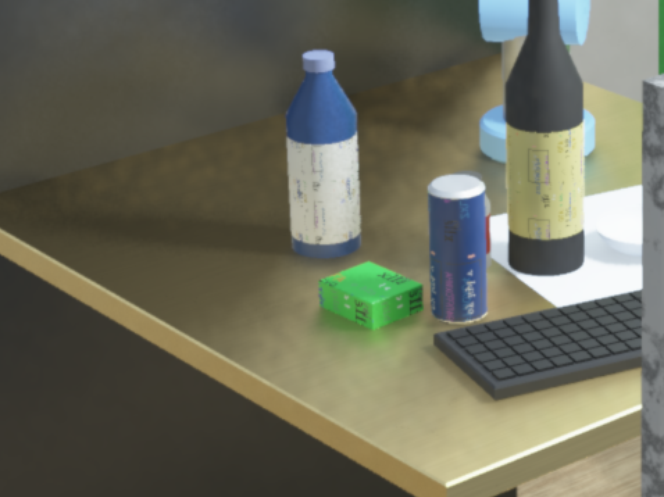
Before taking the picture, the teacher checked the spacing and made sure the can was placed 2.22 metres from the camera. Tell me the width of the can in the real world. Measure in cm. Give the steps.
Depth ≈ 222.0 cm (your figure)
Opposite edges: (430, 250), (486, 249)
Span in the image = sqrt((486 - 430)^2 + (250 - 249)^2) = 56 px
Focal length ≈ 2510 px
Real span = depth * span in the image / focal length = 222.0 * 56 / 2510 = 5.0 cm
